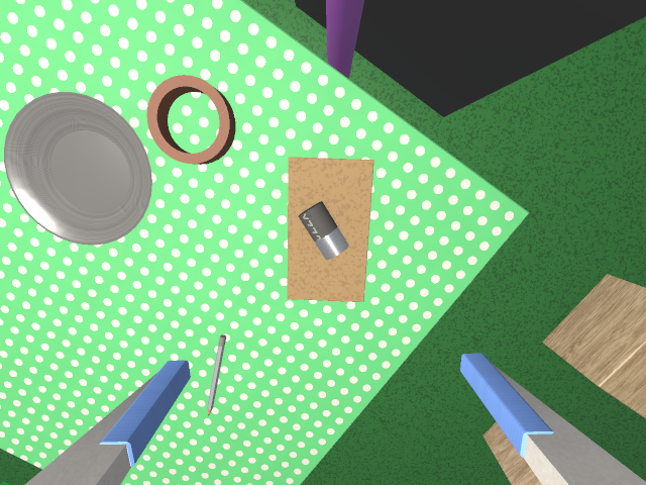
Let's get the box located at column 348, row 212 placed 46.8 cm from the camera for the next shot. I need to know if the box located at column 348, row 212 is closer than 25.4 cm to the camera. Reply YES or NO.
NO

